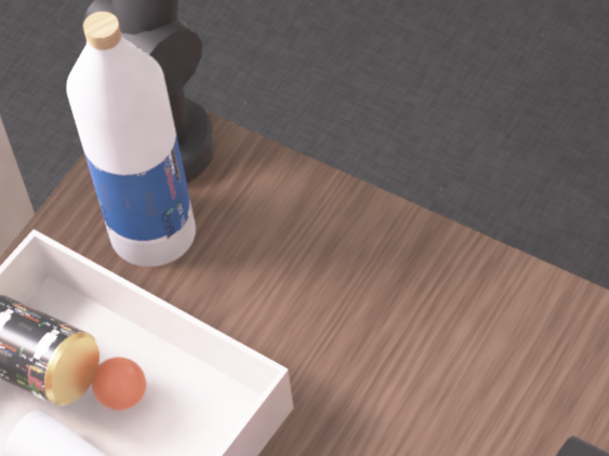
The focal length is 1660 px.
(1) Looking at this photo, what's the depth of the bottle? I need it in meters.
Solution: The camera is 1.53 m from the bottle.
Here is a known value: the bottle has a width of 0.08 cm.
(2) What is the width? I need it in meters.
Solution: 0.08 cm can't be right. It looks like about 0.08 m.
